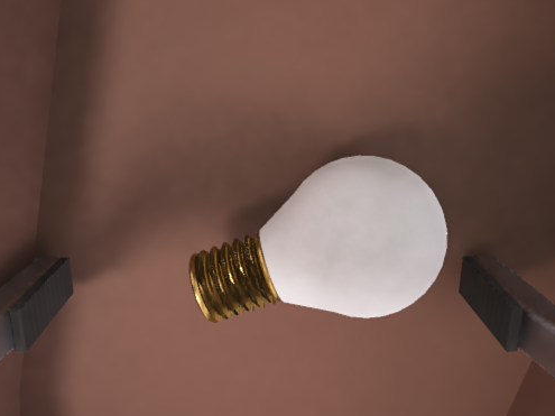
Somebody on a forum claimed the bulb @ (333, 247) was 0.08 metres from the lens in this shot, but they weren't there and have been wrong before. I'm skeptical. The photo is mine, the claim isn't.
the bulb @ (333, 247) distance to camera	0.09 metres.
